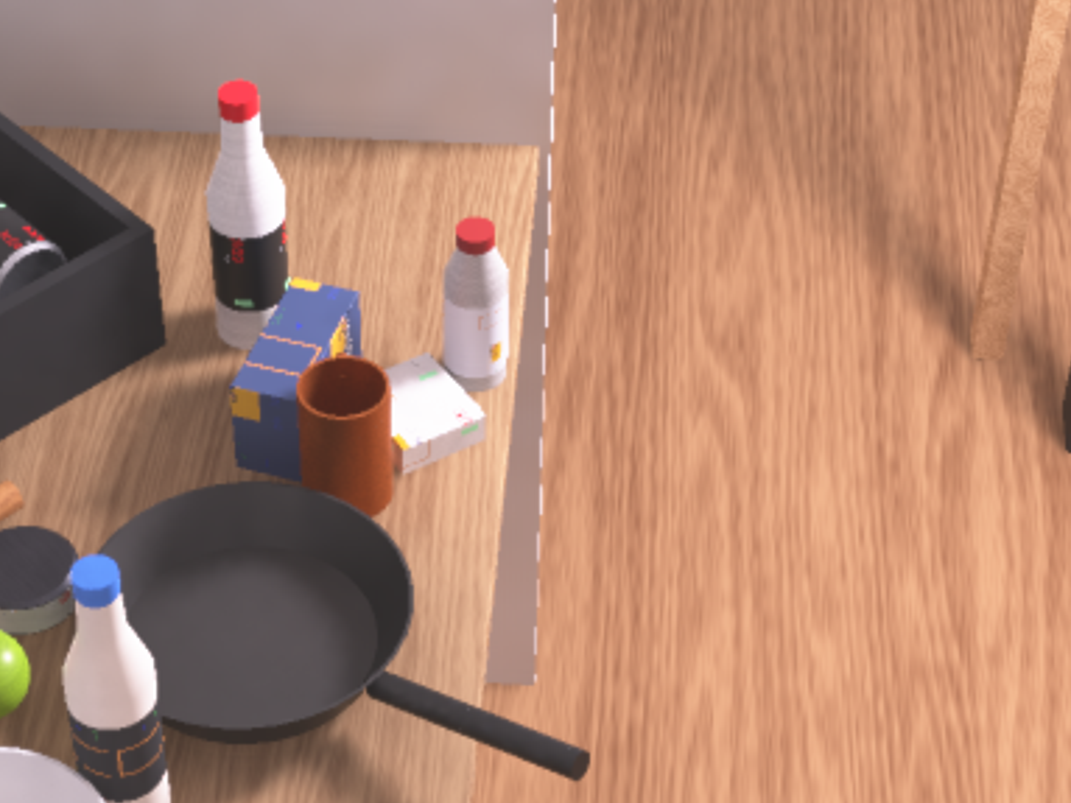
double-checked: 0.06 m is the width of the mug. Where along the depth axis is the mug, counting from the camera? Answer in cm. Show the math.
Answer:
True size = 6.0 cm (as stated)
Opposite edges: (301, 436), (390, 433)
Apparent size = √((390 − 301)² + (436 − 433)²) = 89 px
Focal length ≈ 2730 px
Distance = focal length × true size ÷ apparent size = 2730 × 6.0 ÷ 89 = 184.0 cm
